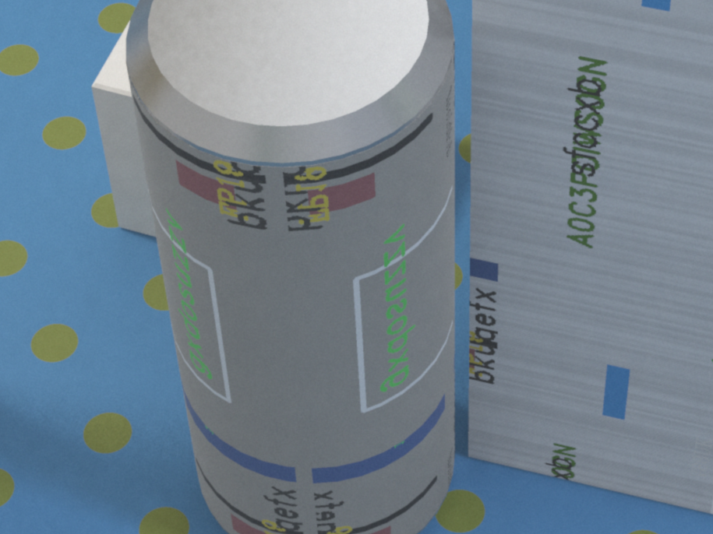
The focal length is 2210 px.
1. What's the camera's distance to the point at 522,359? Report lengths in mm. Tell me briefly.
Around 425 mm.
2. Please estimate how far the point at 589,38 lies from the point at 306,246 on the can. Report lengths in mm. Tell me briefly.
About 56 mm apart.
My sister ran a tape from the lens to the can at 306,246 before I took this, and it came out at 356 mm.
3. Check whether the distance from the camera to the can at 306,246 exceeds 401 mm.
Nope.
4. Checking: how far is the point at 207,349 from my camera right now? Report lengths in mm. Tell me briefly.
It's 390 mm away.
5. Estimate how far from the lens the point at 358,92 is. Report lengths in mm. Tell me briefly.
It's 342 mm away.
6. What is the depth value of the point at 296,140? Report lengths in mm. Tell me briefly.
The depth is 339 mm.
